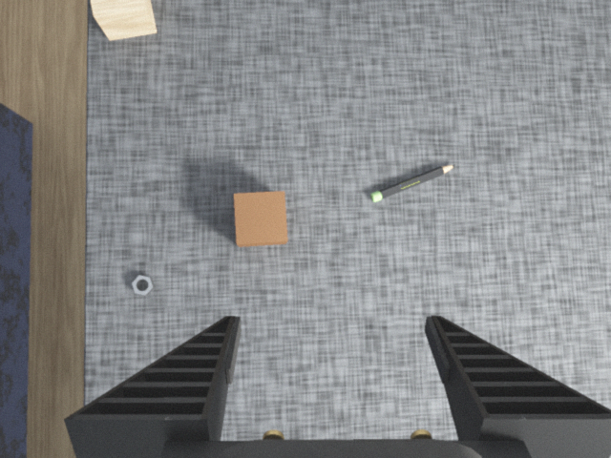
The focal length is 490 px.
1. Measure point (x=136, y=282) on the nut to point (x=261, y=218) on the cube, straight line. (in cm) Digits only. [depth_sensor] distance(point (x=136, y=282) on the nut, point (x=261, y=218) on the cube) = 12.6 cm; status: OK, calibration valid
12.6
